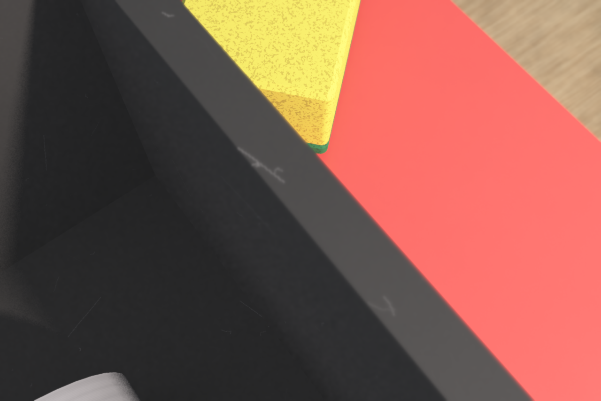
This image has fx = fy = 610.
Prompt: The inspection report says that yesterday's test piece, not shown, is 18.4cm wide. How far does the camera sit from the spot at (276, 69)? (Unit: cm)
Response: About 20.7cm

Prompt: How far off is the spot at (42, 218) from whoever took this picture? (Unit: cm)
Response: About 20.4cm

